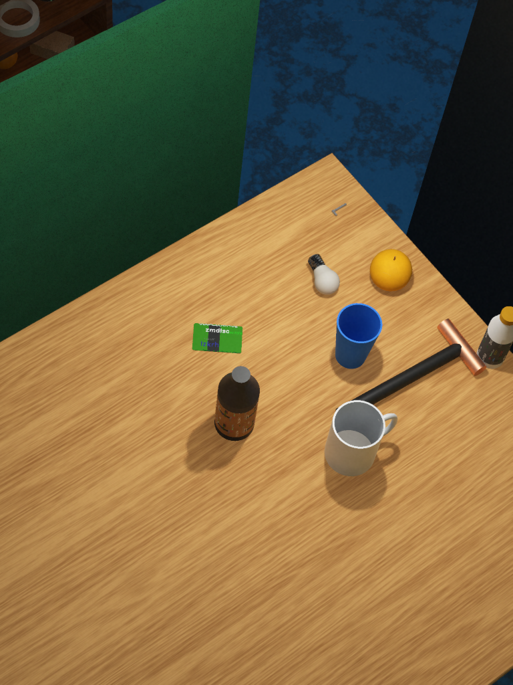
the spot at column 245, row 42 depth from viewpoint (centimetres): 268
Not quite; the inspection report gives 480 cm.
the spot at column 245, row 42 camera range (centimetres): 480
